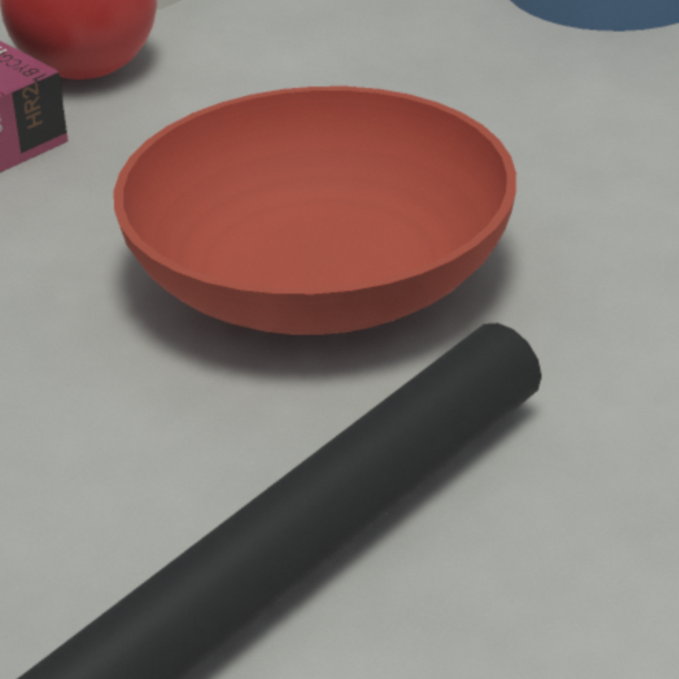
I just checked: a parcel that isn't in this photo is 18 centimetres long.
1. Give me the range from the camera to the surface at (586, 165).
72.2 centimetres
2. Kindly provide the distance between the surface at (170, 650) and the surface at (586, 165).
28 centimetres
